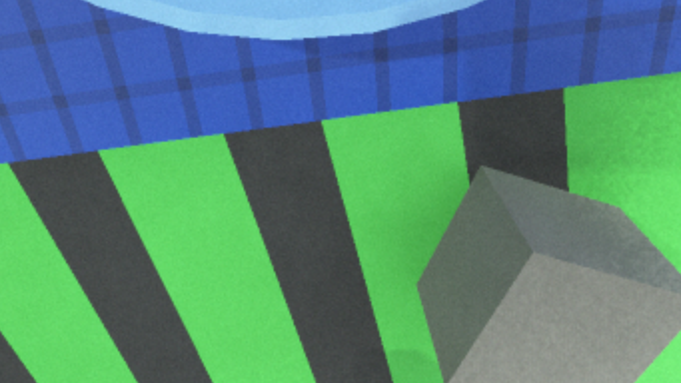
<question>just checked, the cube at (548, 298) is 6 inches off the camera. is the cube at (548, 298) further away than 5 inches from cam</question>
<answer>Yes</answer>
